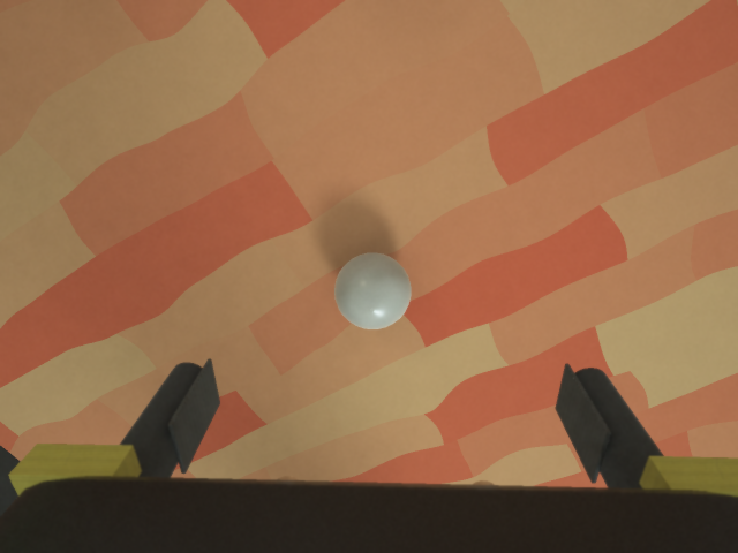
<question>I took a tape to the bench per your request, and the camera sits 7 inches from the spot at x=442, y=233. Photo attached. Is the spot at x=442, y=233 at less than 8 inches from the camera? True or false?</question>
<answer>true</answer>
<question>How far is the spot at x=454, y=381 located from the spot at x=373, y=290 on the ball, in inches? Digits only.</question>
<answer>3</answer>
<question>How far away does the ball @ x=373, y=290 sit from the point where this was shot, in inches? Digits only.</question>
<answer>6</answer>
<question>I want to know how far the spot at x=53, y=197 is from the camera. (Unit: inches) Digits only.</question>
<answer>7</answer>
